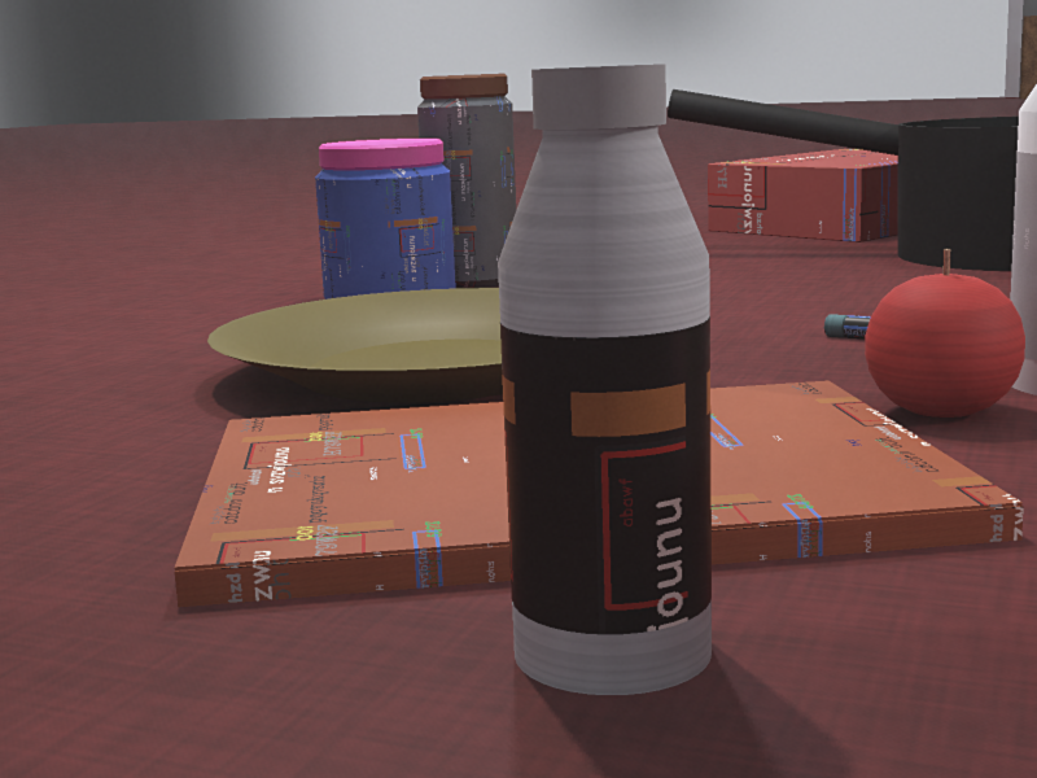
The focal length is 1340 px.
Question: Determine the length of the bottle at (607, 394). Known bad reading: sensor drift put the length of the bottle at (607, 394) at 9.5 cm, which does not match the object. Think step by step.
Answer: Depth: about 29.7 cm
Opposite edges: (596, 66), (618, 693)
Size in pixels = sqrt((618 - 596)^2 + (693 - 66)^2) = 627 px
True size = depth * size in pixels / focal length = 29.7 * 627 / 1340 = 13.9 cm
